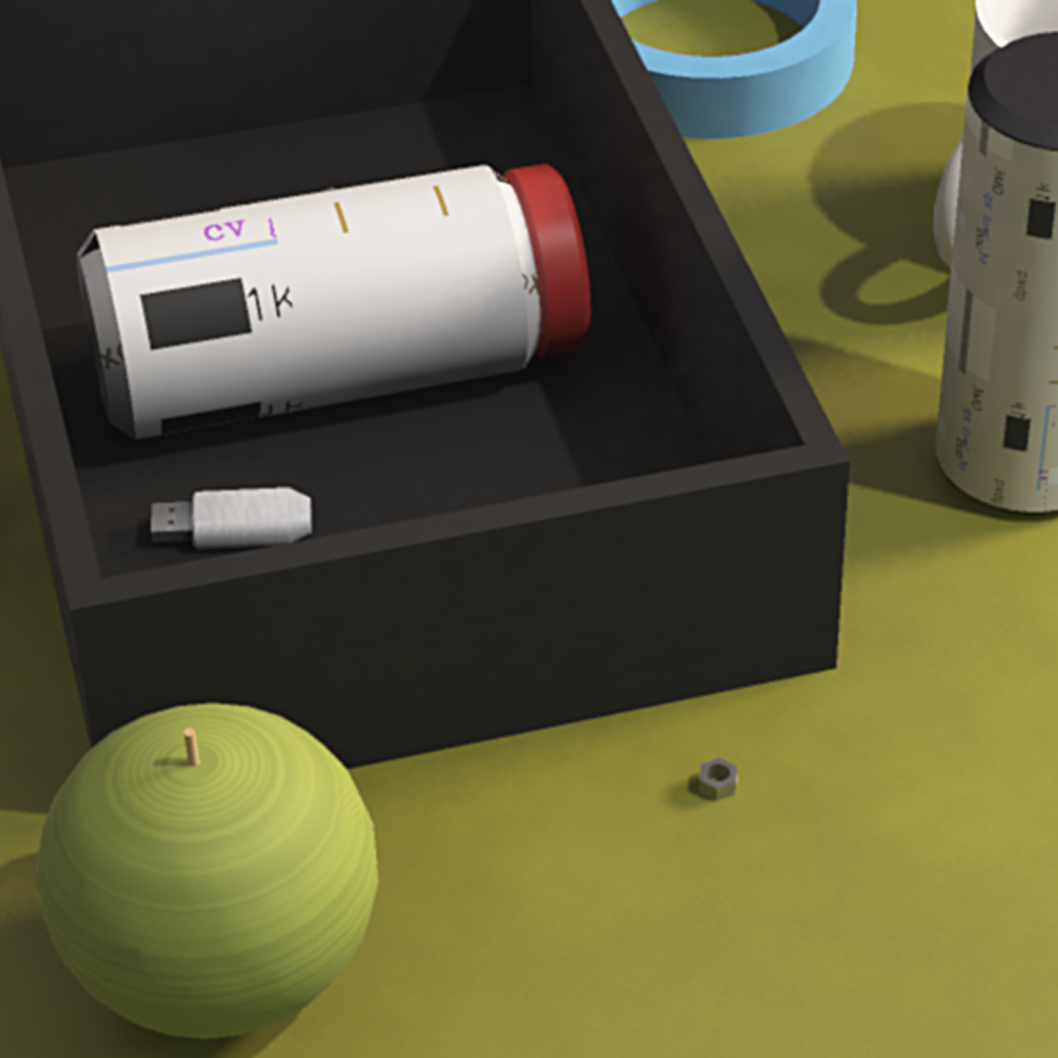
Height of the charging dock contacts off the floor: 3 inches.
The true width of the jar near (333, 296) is 2 inches.
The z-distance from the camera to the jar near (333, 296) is 34 inches.
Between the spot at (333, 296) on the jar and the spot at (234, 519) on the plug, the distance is 3 inches.
